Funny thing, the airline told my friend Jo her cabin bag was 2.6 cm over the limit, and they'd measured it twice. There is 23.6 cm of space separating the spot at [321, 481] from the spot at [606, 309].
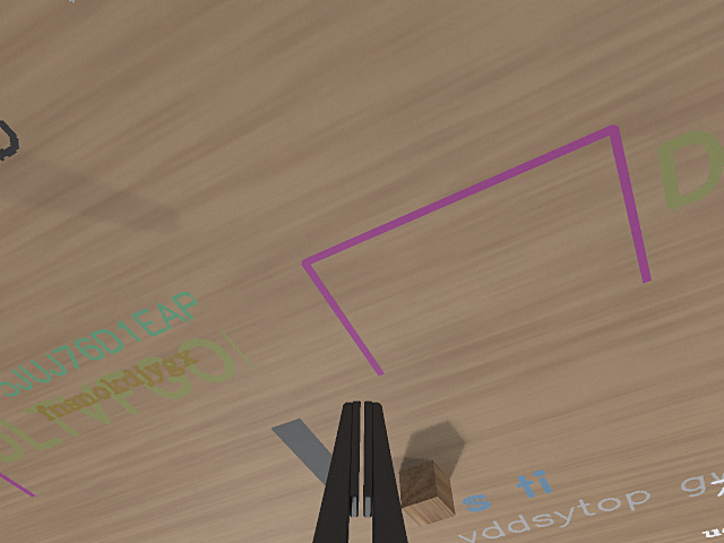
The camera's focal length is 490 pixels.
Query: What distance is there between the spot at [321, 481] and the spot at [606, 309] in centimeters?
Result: 23.6 centimetres.
